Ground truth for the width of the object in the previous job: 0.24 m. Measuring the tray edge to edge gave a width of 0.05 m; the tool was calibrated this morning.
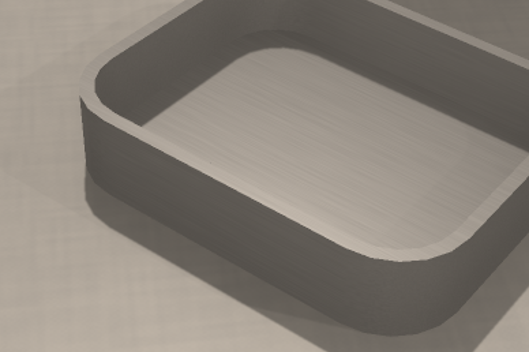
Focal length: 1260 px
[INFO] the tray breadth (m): 0.05
